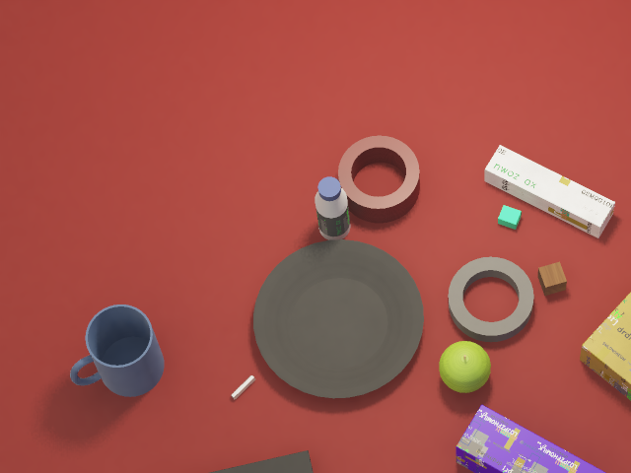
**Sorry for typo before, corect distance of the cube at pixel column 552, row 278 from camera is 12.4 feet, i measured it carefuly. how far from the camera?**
It's 12.4 feet, as stated.

